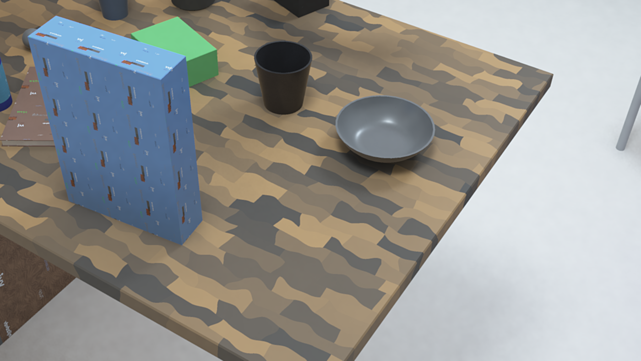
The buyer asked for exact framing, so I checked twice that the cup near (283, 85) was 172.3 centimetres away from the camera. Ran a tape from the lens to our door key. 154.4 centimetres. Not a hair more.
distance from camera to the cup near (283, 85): 172.3 centimetres
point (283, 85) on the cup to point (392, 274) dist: 48.9 centimetres
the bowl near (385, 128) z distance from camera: 175.7 centimetres
